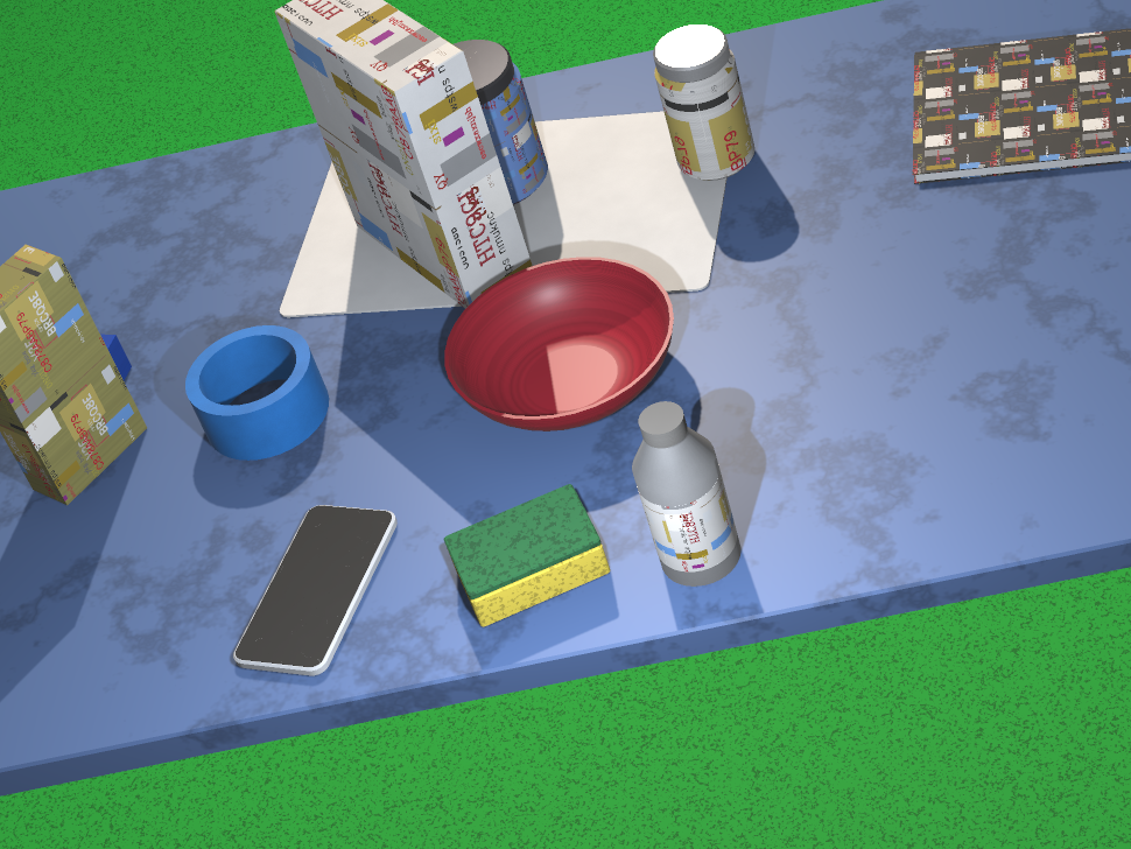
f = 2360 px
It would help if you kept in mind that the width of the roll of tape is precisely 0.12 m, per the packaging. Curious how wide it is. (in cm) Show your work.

Real size = 12.0 cm, as given
There's nothing to calculate: the width is 12.0 cm.
